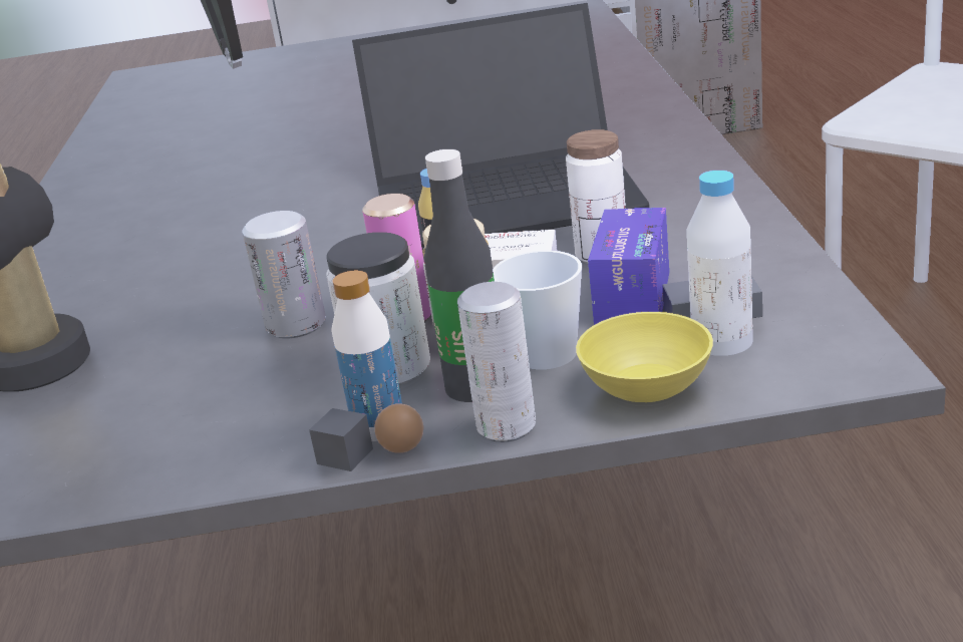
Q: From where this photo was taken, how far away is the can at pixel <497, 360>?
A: 998 mm
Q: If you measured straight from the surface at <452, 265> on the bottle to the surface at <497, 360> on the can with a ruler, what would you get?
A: 100 mm
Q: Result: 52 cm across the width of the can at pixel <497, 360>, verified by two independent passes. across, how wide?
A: About 52 mm, going by the photo. Is 52 cm a typo?
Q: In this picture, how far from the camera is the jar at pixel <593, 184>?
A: 1277 mm
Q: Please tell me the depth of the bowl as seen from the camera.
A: 1122 mm
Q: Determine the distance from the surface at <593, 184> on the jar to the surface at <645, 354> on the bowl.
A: 239 mm
